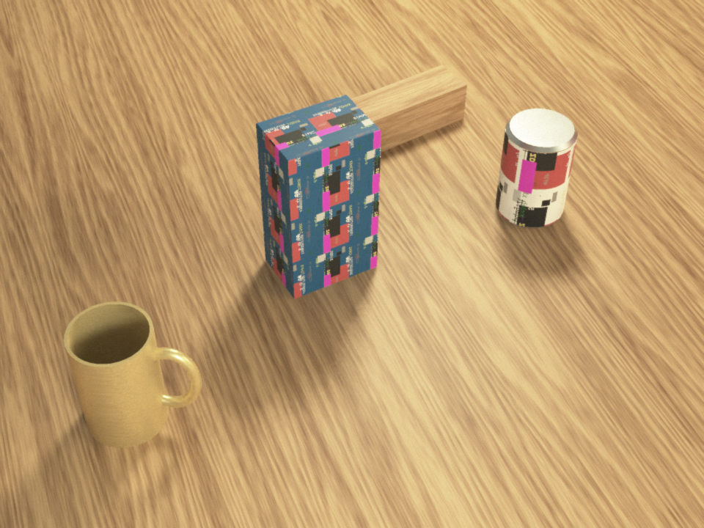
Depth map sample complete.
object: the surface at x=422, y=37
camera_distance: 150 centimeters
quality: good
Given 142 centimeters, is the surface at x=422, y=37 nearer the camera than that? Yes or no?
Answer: No
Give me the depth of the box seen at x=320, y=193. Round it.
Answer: 104 centimeters
